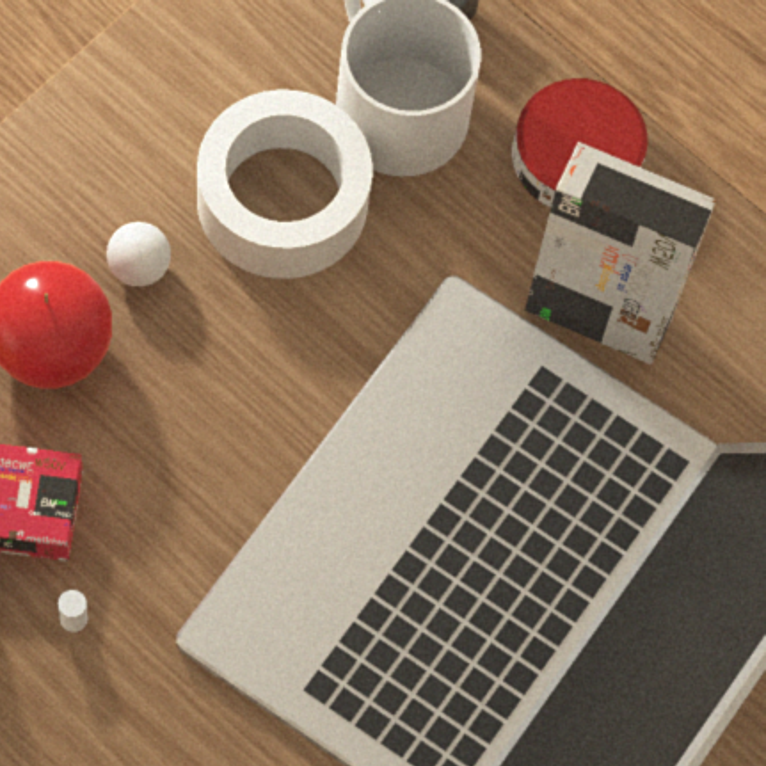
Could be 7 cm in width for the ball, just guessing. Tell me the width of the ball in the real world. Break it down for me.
Distance from the camera ≈ 198.9 cm
Opposite edges: (107, 254), (169, 254)
Size in pixels = 169 - 107 = 62 px
Focal length ≈ 3140 px
Actual size = distance from the camera · size in pixels / focal length = 198.9 · 62 / 3140 = 3.9 cm
